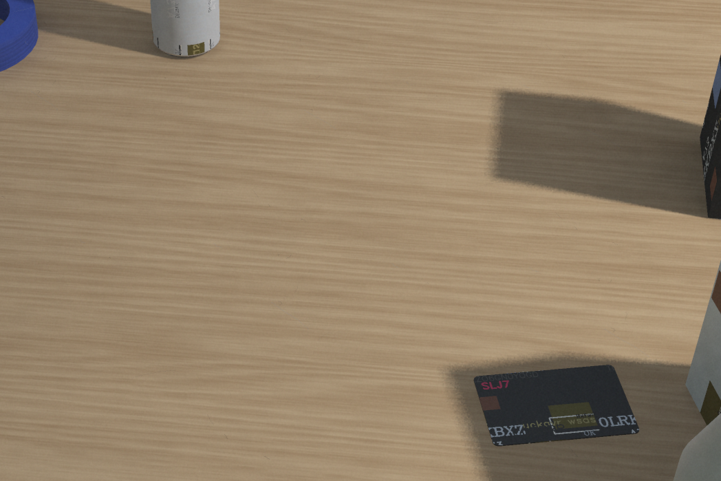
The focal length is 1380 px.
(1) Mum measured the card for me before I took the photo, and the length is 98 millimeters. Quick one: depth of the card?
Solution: 924 millimeters
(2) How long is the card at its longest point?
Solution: 98 millimeters
